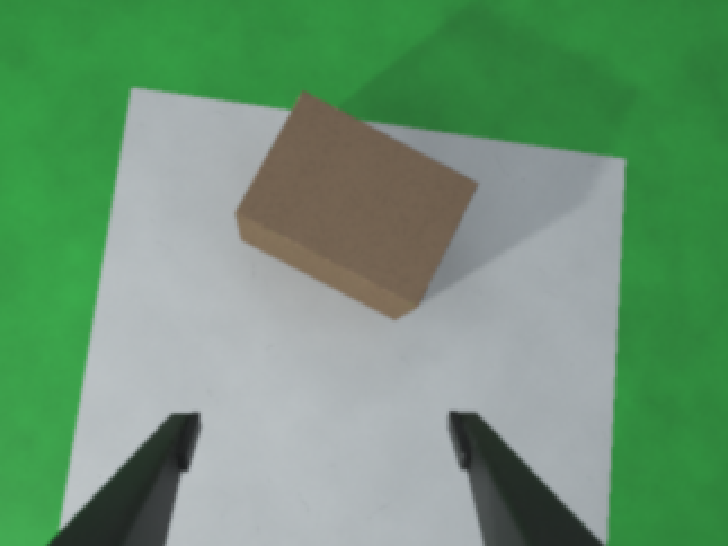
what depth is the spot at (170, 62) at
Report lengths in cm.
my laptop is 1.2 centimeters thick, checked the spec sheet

45

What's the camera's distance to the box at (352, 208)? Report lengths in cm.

37.3

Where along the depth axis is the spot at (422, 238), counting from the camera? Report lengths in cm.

37.6

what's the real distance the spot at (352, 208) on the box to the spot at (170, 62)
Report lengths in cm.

19

